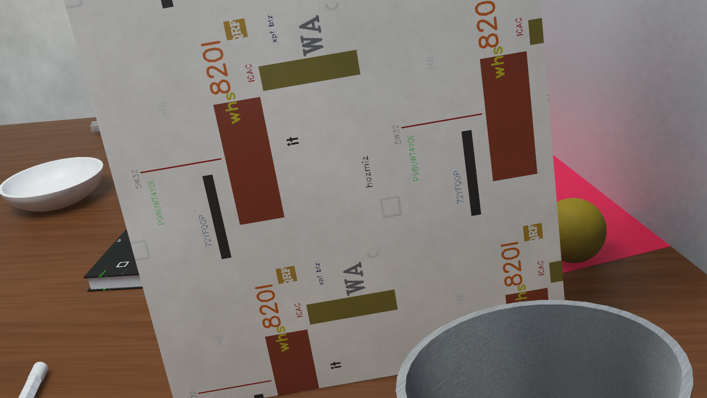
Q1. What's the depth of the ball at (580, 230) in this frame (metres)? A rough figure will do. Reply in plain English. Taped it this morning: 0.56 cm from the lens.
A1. That 0.56 cm doesn't fit this picture. I'd estimate 0.56 m.

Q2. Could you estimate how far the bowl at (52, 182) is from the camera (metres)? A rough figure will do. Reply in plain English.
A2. I'd say 0.86 m.

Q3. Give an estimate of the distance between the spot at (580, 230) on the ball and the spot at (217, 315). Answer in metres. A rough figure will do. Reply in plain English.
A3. Close to 0.22 m.

